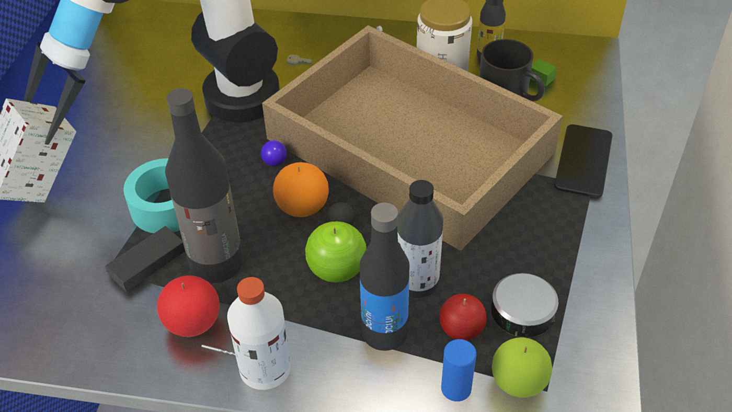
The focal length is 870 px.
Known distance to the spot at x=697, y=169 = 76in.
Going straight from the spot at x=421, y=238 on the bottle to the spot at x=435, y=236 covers 0.9in.
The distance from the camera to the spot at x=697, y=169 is 76in.
